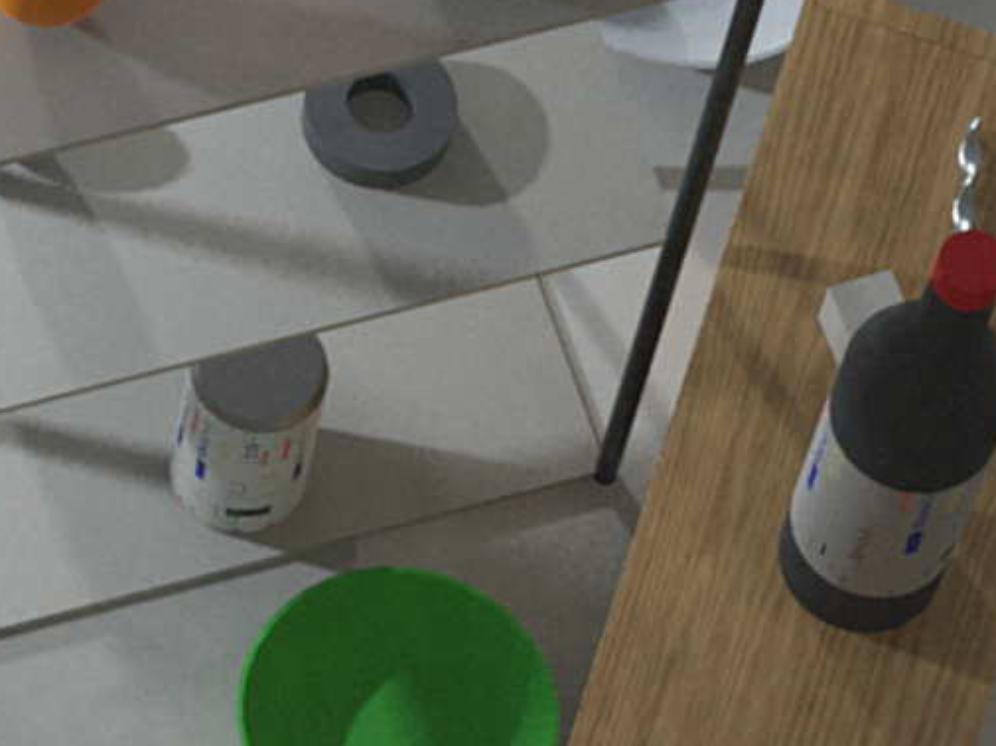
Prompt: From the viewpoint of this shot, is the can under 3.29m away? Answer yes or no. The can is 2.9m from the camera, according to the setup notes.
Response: yes

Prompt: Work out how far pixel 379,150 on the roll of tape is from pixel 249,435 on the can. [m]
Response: 0.14

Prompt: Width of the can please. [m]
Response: 0.05

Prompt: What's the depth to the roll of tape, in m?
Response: 2.82

